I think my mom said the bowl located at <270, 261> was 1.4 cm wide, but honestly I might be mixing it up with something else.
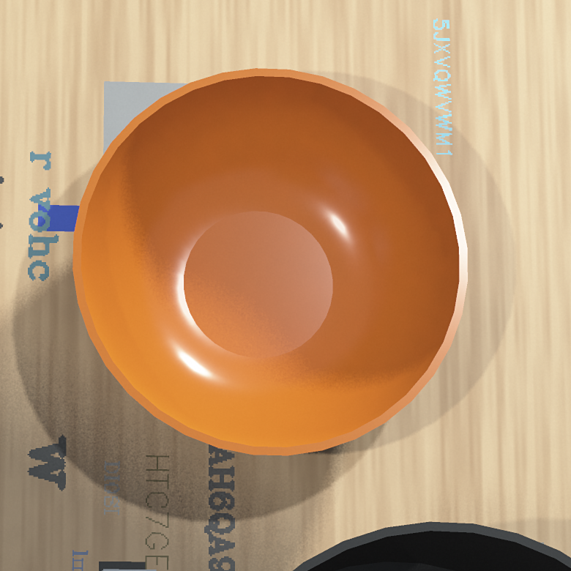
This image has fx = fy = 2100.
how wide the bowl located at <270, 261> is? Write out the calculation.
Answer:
Distance from the camera ≈ 75.4 cm
Edge pixels: (72, 261), (467, 261)
Apparent span = 467 - 72 = 395 px
Actual span = distance from the camera × apparent span / focal length = 75.4 × 395 / 2100 = 14.2 cm
